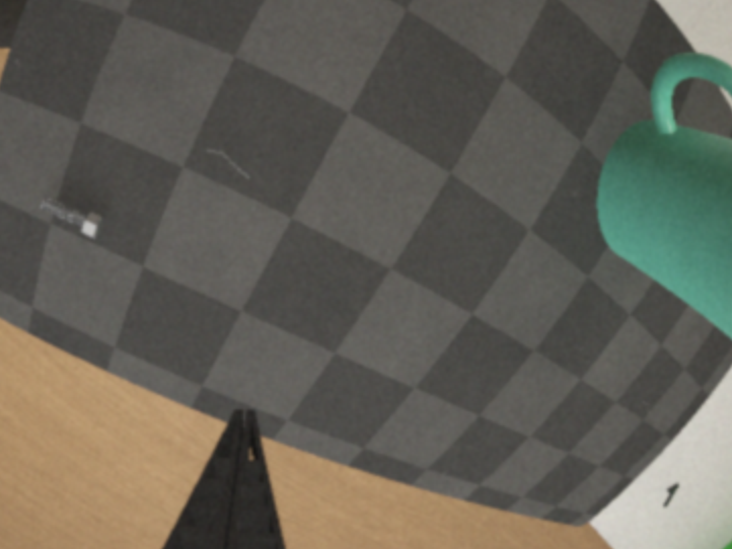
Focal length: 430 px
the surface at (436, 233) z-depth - 19.1 centimetres
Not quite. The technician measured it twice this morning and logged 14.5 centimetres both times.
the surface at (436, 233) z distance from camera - 14.5 centimetres
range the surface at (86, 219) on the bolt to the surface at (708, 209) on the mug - 18.7 centimetres
